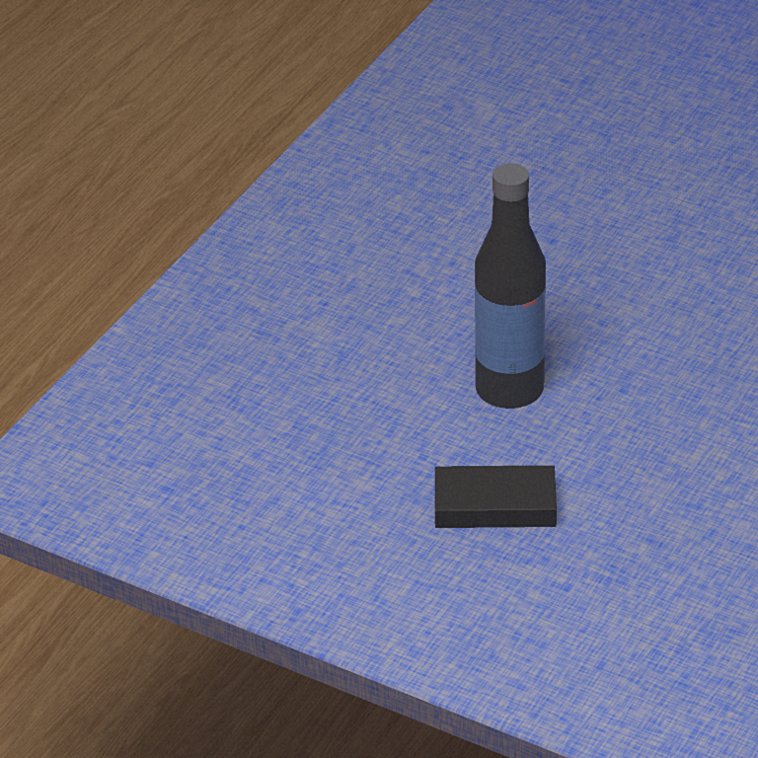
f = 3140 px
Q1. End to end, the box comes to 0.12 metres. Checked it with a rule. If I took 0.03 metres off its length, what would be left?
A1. 0.09 metres

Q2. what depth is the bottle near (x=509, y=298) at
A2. ~3.2 metres

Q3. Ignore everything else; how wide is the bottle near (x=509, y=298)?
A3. ~0.07 metres

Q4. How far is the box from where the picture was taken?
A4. ~3.16 metres

